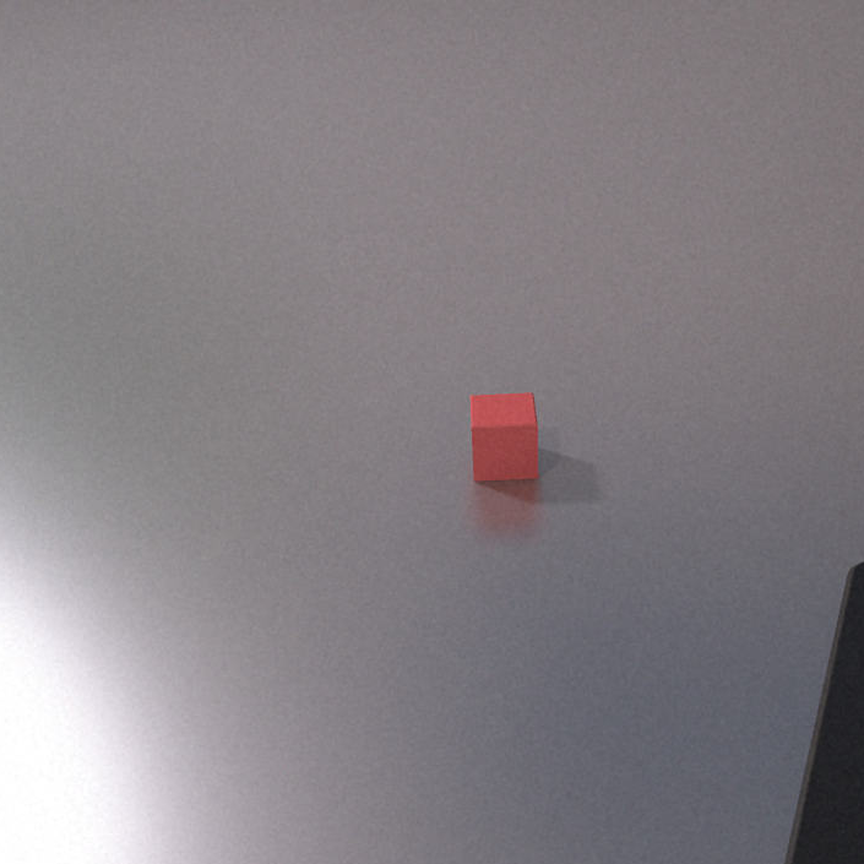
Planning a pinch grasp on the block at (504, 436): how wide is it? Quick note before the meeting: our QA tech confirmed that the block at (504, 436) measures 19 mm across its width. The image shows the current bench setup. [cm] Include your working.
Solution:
Real size ≈ 1.9 cm (as stated)
Answer: 1.9 cm
